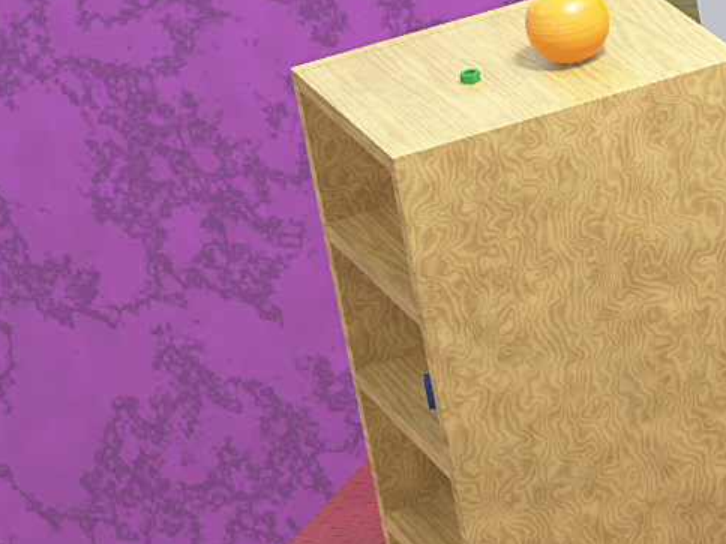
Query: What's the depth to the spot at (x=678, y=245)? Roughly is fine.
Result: About 4.8 meters.
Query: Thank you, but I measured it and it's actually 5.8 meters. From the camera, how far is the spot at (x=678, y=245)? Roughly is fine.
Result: You said it's 5.8 meters.
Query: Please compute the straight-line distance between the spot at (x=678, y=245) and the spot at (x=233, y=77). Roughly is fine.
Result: It comes to 1.4 meters.
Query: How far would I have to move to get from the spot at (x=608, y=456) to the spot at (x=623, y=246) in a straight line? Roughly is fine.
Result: Straight line: 0.2 meters.
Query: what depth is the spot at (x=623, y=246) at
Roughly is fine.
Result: 5.8 meters from the camera.
